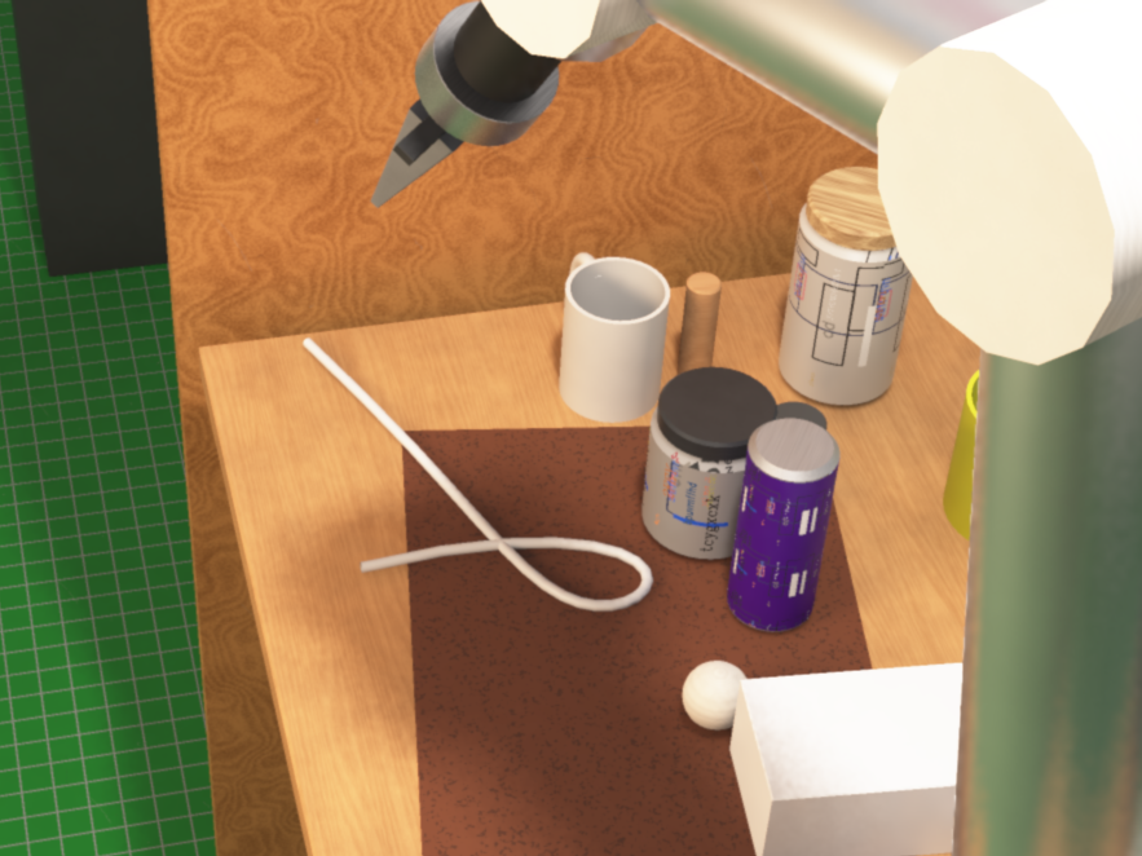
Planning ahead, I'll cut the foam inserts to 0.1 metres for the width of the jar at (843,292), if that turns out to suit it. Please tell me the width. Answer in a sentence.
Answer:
The jar at (843,292) has a width of 0.08 metres.
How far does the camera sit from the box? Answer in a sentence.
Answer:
Measured from the camera, the box is 1.32 metres away.
